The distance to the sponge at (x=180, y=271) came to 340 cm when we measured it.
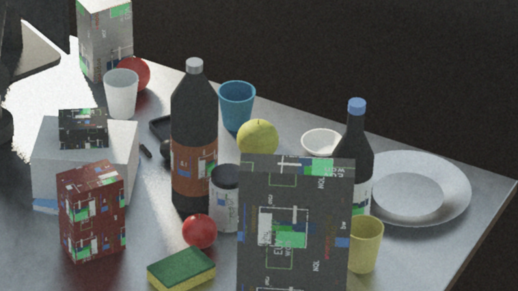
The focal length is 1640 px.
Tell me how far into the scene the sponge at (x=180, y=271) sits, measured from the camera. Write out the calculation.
Depth = 340.0 cm (as stated)
Answer: 340.0 cm
